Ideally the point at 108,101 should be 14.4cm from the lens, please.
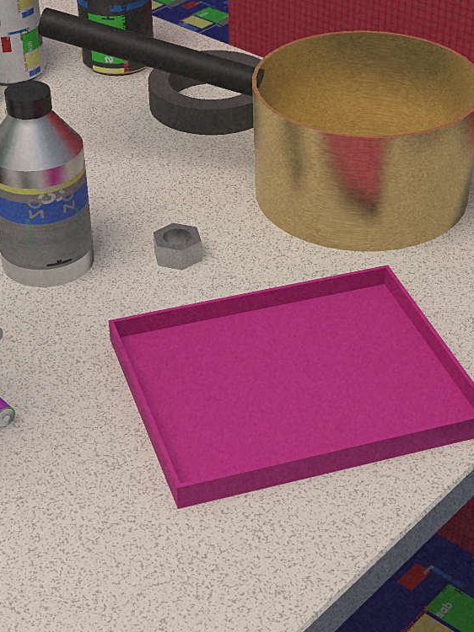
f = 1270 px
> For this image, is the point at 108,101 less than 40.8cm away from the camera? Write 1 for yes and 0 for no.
0
